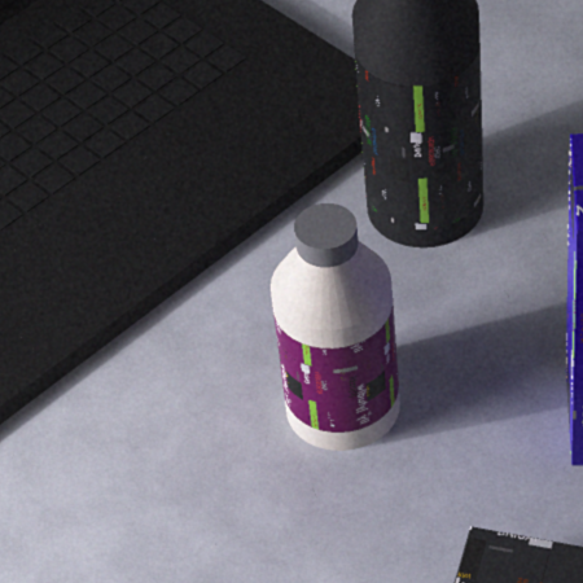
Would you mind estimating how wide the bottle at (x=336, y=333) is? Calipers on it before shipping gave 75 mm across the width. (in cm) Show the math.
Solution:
Physical size ~ 7.5 cm (your figure)
No estimate is needed, so the answer is 7.5 cm.
